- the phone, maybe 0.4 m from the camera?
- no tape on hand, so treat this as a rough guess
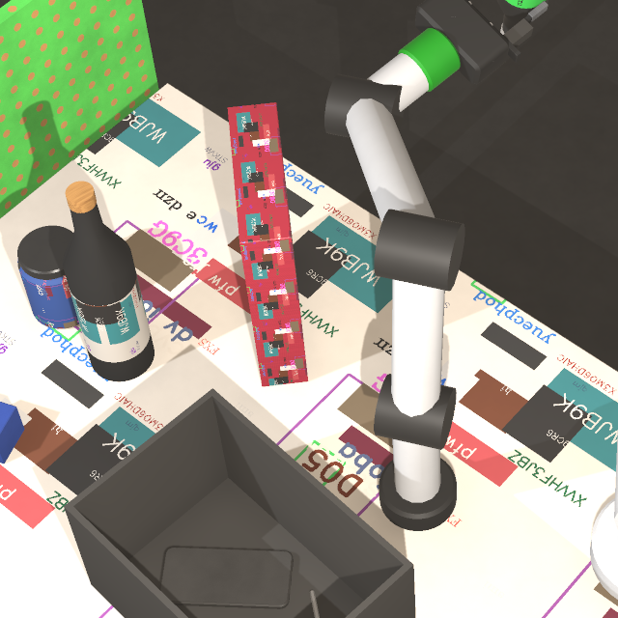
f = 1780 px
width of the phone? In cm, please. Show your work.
Depth ≈ 192.6 cm
Edge pixels: (225, 607), (227, 549)
Apparent size = √((227 - 225)² + (607 - 549)²) = 58 px
Actual size = depth × apparent size / focal length = 192.6 × 58 / 1780 = 6.3 cm
